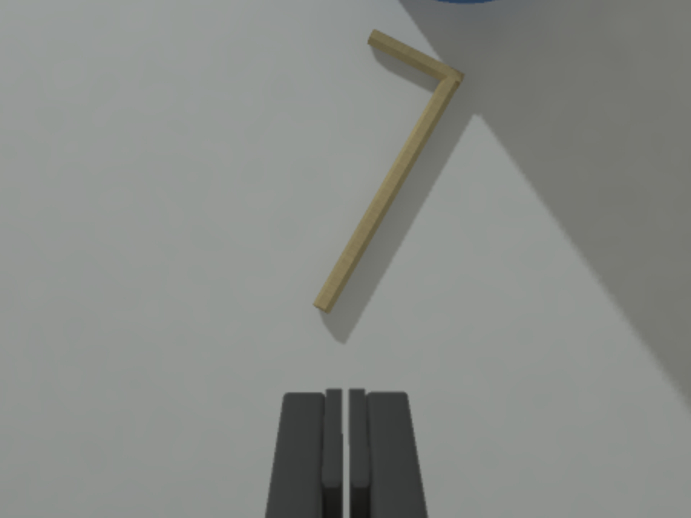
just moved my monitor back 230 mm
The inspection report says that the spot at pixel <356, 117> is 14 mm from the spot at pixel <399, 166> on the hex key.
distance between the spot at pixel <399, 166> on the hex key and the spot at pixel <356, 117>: 14 mm
